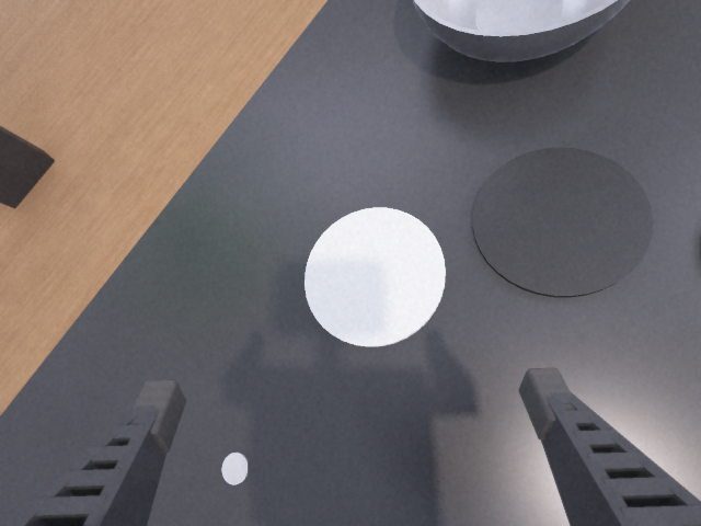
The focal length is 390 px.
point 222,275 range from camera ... 29 centimetres
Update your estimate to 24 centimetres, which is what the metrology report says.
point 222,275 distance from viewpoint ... 24 centimetres
